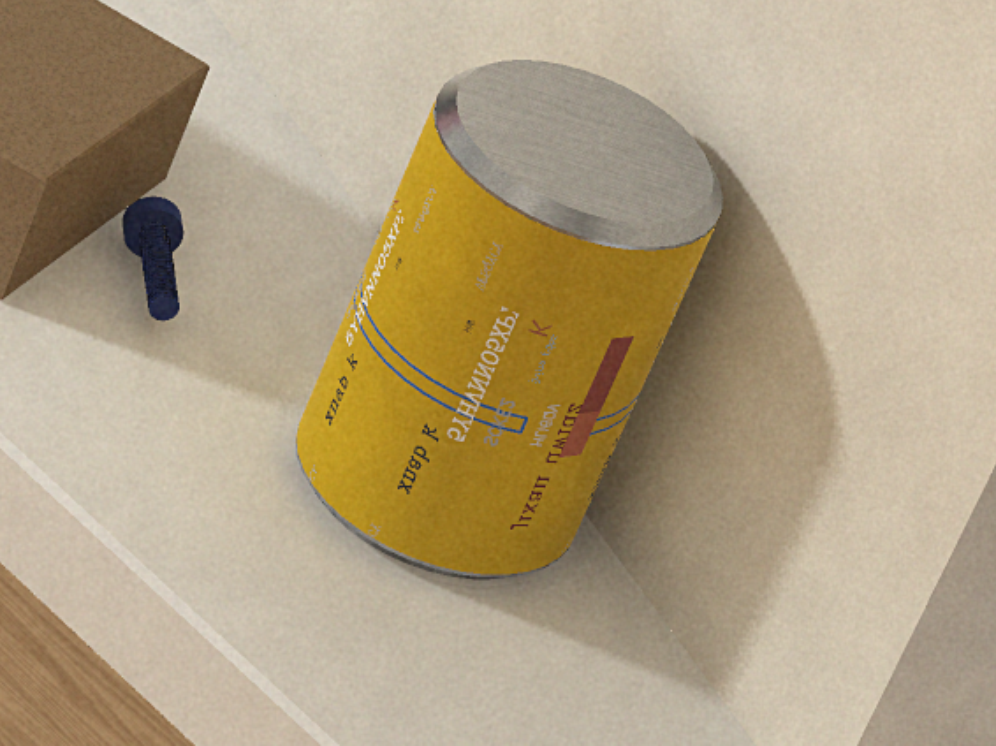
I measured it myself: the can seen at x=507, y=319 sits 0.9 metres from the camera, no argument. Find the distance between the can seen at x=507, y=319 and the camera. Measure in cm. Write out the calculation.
Distance ≈ 90.0 cm (your figure)
No estimate is needed, so the answer is 90.0 cm.
